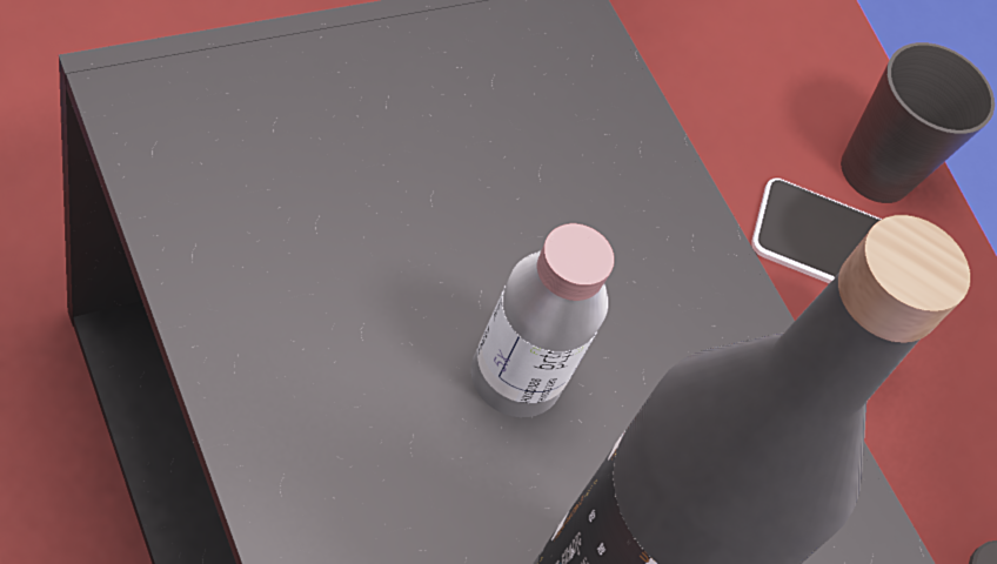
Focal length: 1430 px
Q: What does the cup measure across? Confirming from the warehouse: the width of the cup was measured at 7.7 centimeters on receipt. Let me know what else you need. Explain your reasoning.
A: Real size = 7.7 cm (given)
Answer: 7.7 cm
